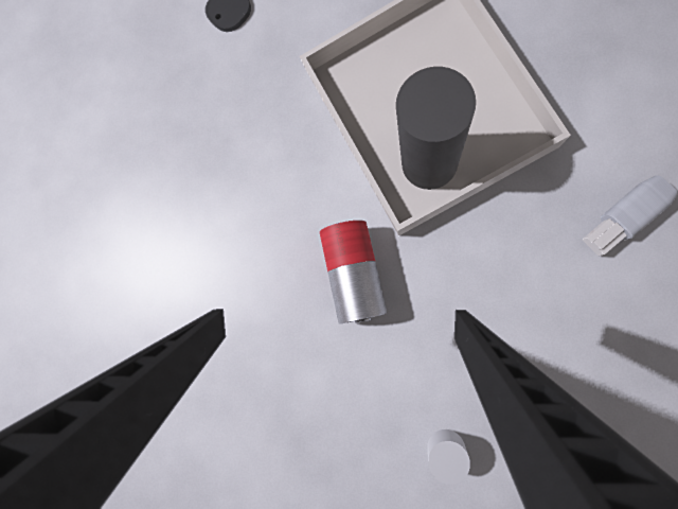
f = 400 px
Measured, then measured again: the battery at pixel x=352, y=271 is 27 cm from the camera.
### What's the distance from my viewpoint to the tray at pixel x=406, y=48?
It's 31.4 cm away.

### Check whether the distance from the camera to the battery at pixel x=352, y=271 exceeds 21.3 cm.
yes

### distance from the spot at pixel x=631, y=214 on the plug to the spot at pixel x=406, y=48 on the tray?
Straight line: 20.6 cm.

